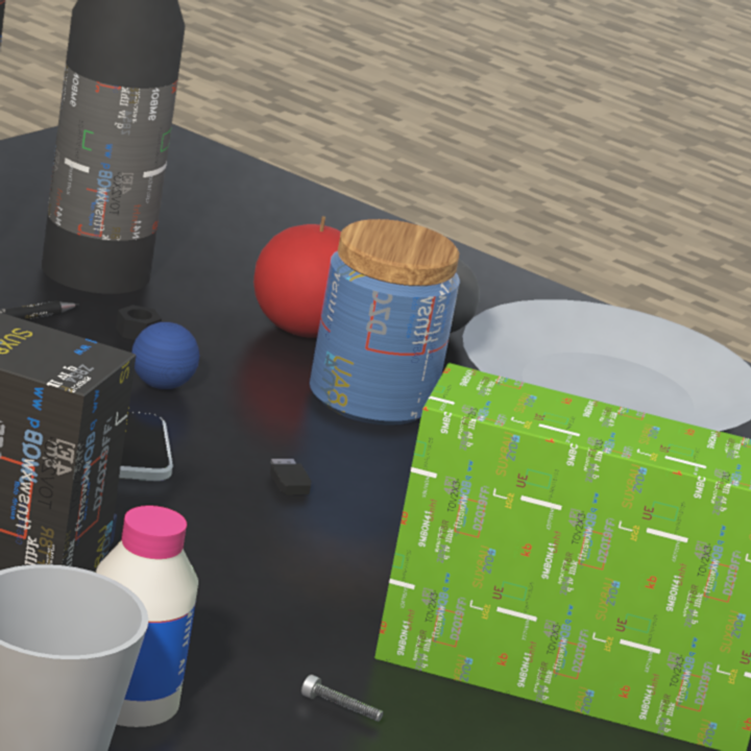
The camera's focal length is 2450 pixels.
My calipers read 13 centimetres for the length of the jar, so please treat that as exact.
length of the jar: 13 centimetres.
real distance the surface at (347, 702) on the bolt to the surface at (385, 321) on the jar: 34 centimetres.
